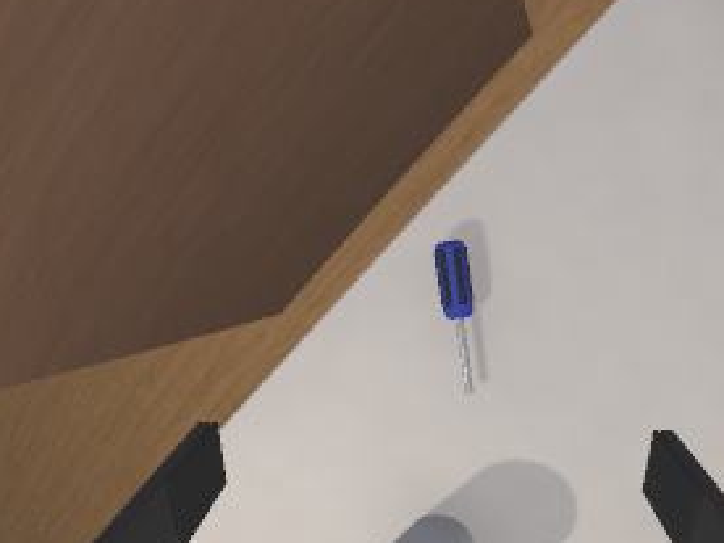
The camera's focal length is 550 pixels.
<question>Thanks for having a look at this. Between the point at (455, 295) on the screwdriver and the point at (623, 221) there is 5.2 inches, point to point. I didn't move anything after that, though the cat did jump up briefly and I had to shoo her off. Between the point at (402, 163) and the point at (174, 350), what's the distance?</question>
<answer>38.4 inches</answer>
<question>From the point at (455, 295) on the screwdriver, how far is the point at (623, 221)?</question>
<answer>5.2 inches</answer>
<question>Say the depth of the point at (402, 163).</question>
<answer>51.8 inches</answer>
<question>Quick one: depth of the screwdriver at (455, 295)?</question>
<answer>15.4 inches</answer>
